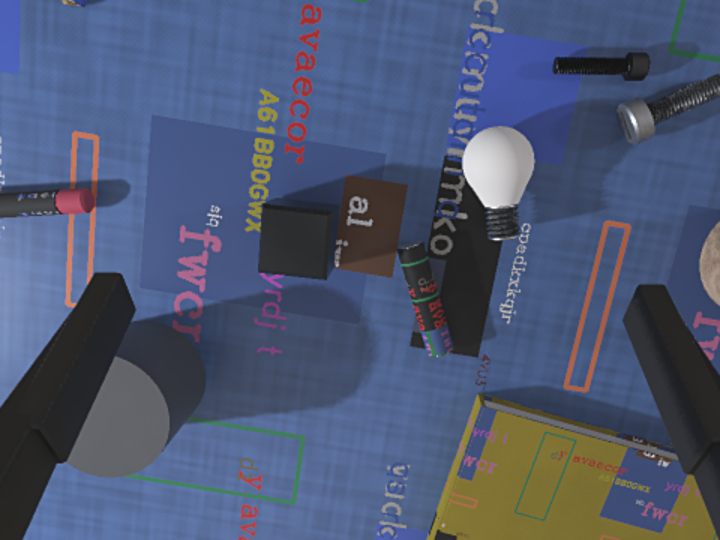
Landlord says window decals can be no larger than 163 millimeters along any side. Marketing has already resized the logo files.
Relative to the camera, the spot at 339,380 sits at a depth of 232 millimeters.
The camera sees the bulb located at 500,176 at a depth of 187 millimeters.
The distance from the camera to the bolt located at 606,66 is 192 millimeters.
